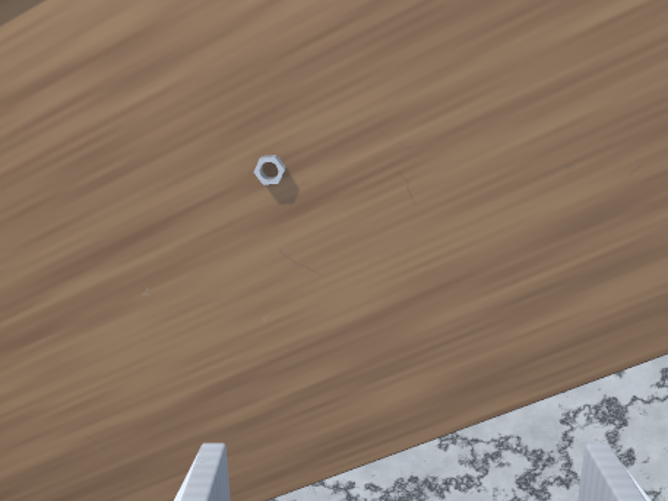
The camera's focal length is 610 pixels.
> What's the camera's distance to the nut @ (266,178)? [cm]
around 22 cm
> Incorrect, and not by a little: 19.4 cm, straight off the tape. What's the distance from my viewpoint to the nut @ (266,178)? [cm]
19.4 cm
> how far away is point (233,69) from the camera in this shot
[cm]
around 18.7 cm
